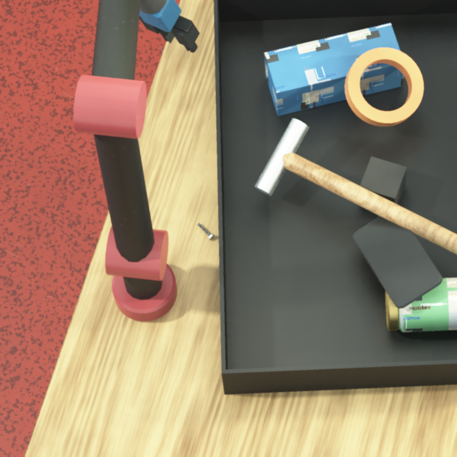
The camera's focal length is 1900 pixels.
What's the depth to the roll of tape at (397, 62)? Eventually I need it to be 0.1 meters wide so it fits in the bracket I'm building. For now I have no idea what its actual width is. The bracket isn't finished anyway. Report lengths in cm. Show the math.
Actual span ≈ 10.9 cm
Edge pixels: (354, 63), (414, 111)
Span in the image = √((414 - 354)² + (111 - 63)²) = 77 px
Depth = focal length × actual span / span in the image = 1900 × 10.9 / 77 = 269.0 cm
